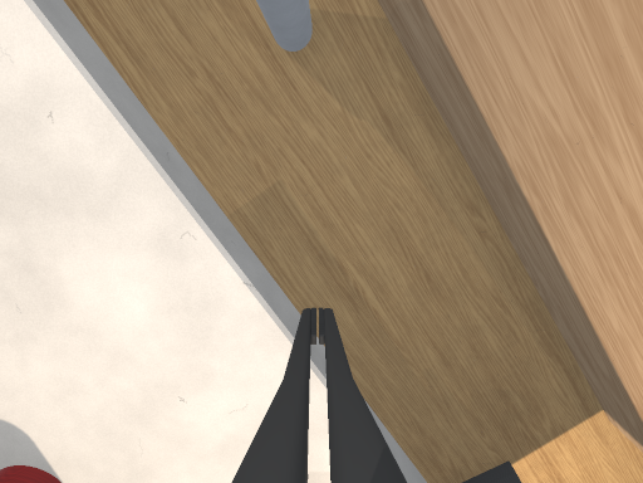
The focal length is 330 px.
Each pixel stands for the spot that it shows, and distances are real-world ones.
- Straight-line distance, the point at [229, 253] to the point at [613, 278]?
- about 631 millimeters
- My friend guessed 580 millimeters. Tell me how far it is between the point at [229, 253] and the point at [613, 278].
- about 631 millimeters
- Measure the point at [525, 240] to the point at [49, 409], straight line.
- about 855 millimeters
